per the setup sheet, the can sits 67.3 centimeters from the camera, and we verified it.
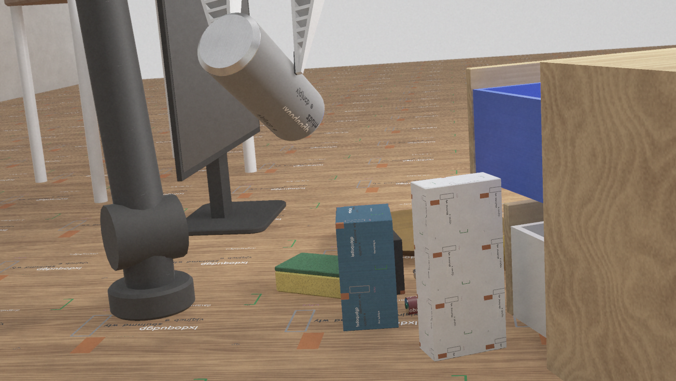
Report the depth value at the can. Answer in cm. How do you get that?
Distance from the camera ≈ 67.3 cm (your figure)
No estimate is needed, so the answer is 67.3 cm.
